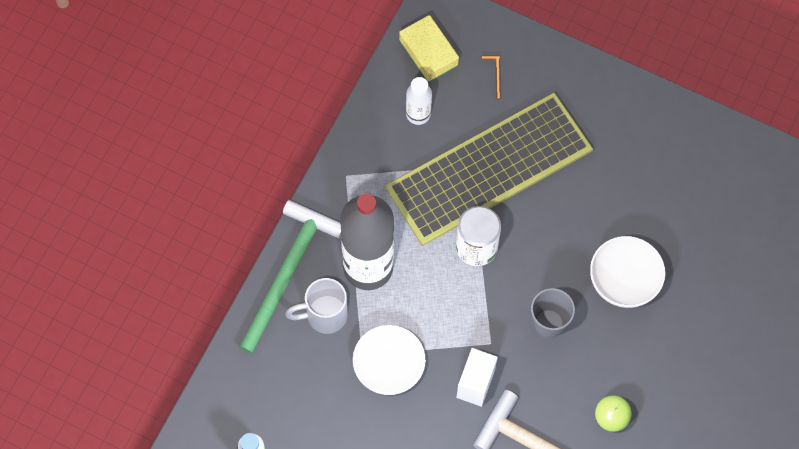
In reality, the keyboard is 0.13 metres wide.
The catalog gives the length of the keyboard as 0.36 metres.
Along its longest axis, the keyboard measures 0.36 metres.
